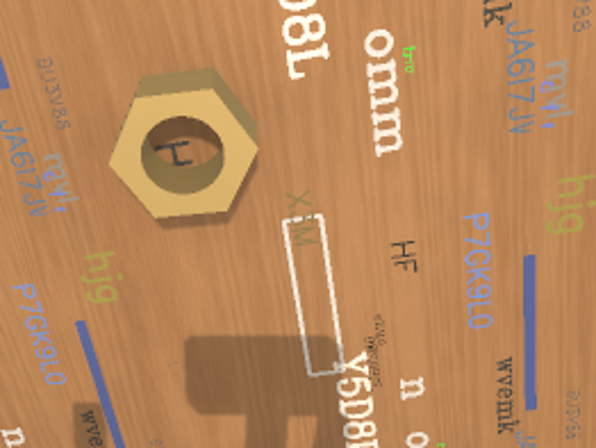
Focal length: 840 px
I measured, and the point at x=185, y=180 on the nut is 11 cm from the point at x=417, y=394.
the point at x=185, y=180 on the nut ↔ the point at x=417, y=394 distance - 11 cm
